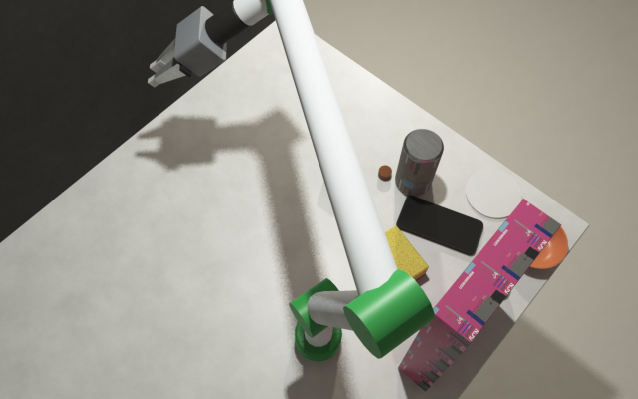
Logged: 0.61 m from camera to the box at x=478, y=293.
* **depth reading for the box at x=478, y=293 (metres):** 0.61
